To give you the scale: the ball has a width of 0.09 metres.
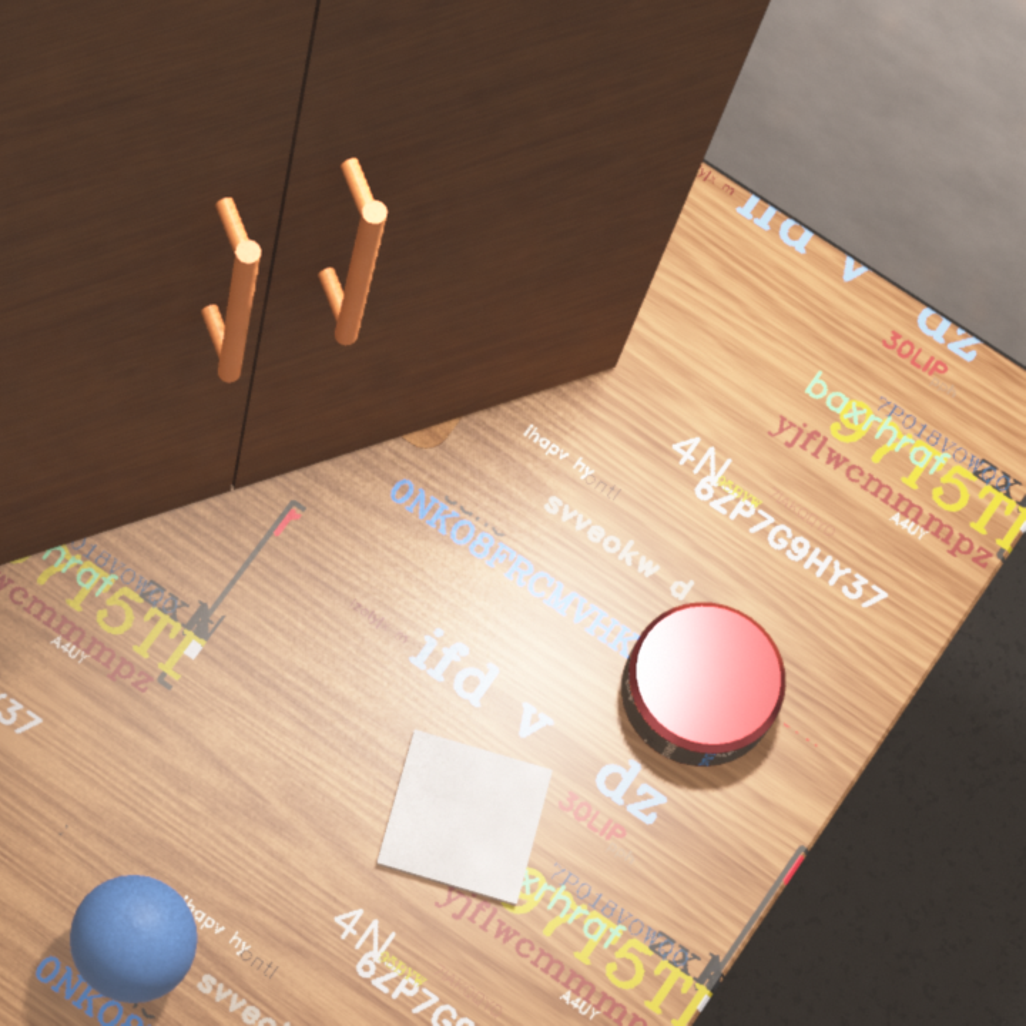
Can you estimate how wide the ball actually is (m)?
According to the information above, 0.09 metres.
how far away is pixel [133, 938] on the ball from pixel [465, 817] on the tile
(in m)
0.29 metres
